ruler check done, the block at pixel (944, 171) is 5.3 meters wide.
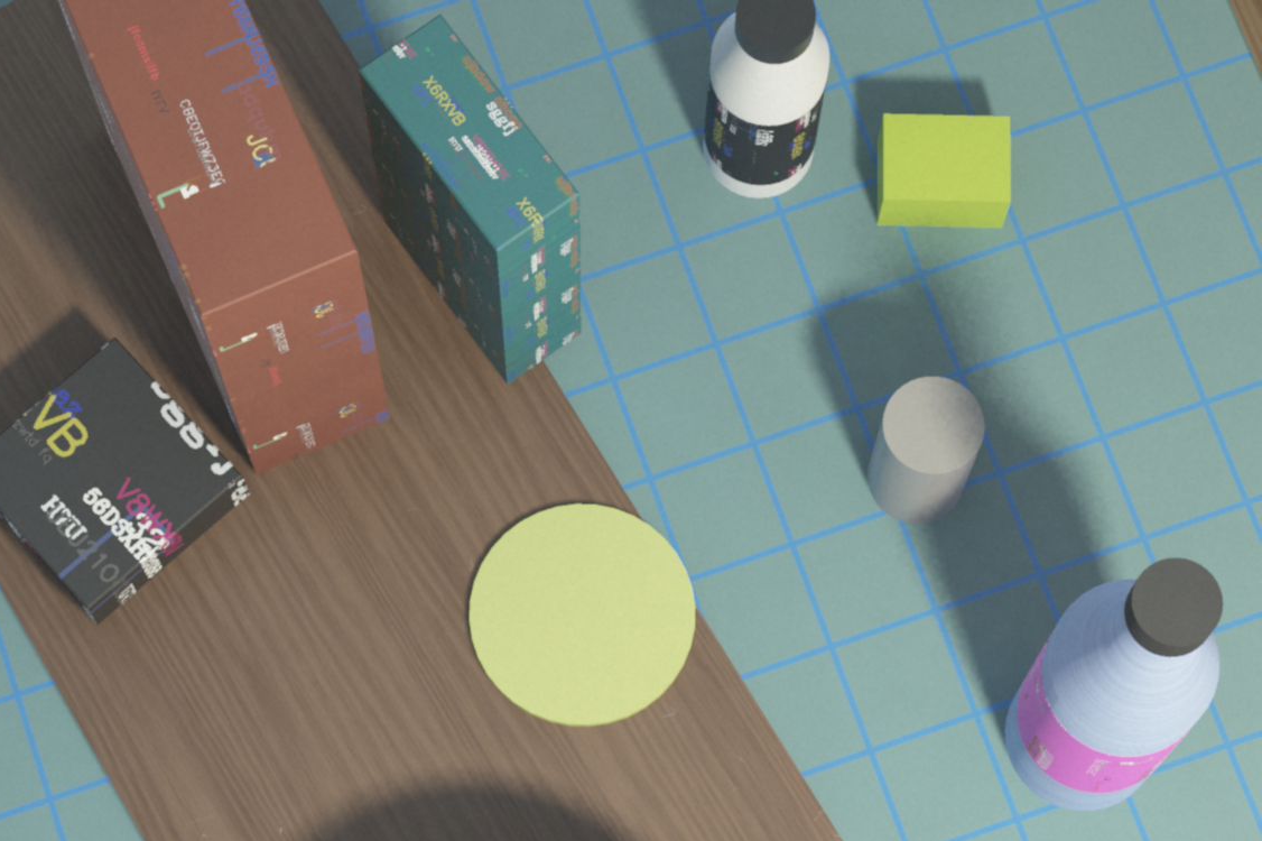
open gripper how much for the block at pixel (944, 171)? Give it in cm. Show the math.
5.3 meters can't be right, so I'll go by the picture.
Distance ≈ 139.9 cm
Opposite edges: (878, 171), (1009, 171)
Size in pixels = 1009 − 878 = 131 px
Focal length ≈ 3490 px
Actual size = distance × size in pixels / focal length = 139.9 × 131 / 3490 = 5.3 cm
